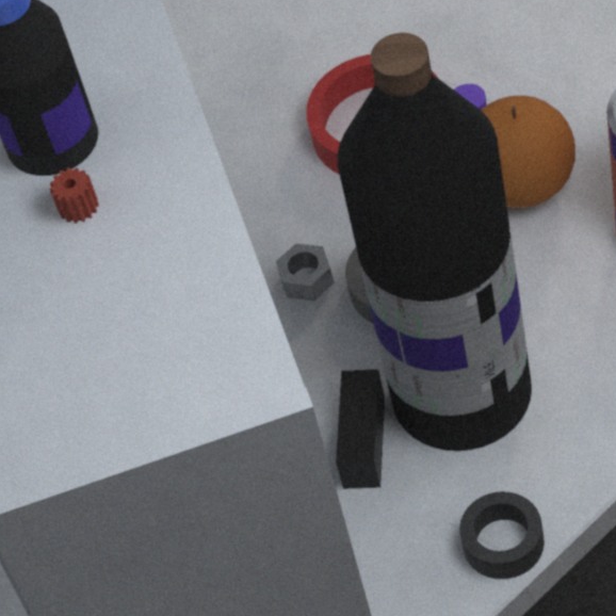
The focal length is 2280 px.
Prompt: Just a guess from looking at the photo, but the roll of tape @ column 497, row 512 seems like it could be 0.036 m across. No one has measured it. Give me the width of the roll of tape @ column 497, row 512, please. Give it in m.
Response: 0.048

